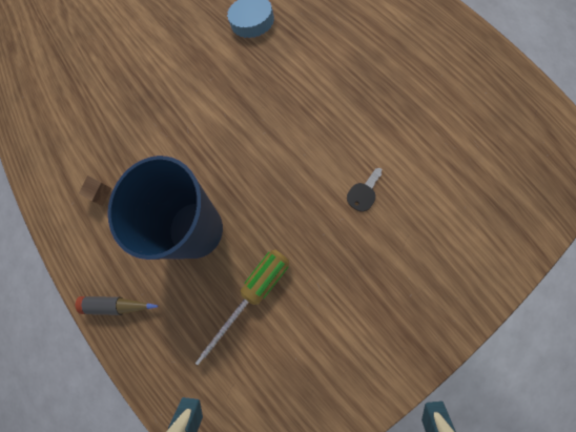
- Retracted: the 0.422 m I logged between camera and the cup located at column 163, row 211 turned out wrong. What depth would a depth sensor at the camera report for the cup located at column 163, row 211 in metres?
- The cup located at column 163, row 211 sits 0.355 m from the camera.
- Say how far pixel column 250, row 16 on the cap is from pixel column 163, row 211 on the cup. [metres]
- Going straight from pixel column 250, row 16 on the cap to pixel column 163, row 211 on the cup covers 0.237 m.
